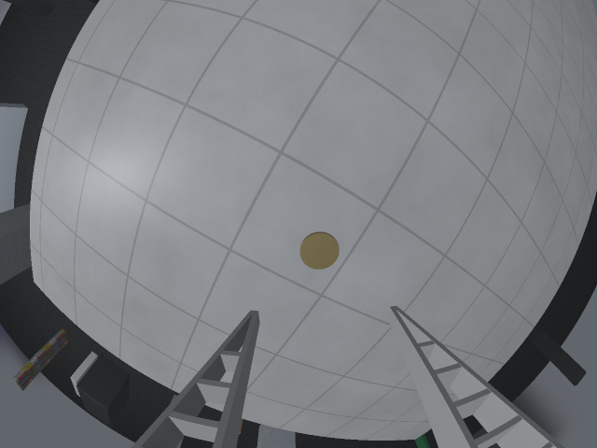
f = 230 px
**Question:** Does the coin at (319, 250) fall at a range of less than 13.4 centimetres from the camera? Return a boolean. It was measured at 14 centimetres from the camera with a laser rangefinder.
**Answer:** False

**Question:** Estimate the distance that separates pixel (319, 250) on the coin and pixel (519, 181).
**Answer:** ~17.9 centimetres

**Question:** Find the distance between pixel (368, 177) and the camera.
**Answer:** ~13.1 centimetres

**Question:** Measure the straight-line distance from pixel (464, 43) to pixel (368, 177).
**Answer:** ~13.5 centimetres

